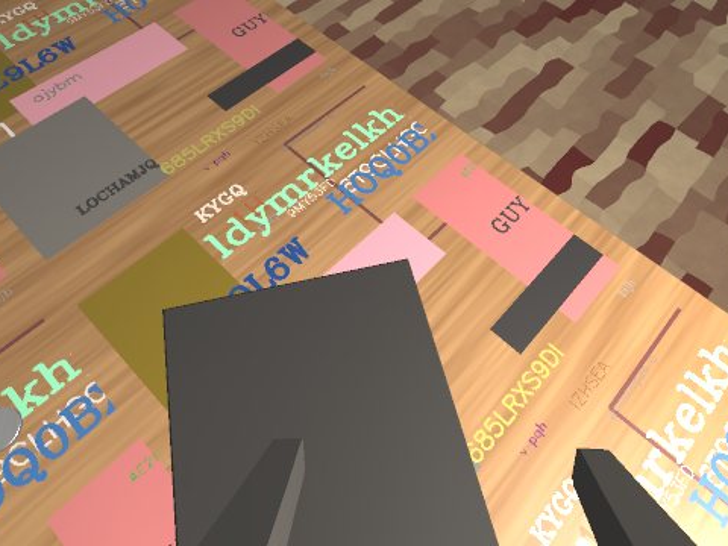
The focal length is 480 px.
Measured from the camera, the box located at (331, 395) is 5.8 inches away.
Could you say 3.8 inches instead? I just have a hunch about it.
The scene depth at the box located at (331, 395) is 5.8 inches.
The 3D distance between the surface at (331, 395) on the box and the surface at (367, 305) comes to 1.2 inches.
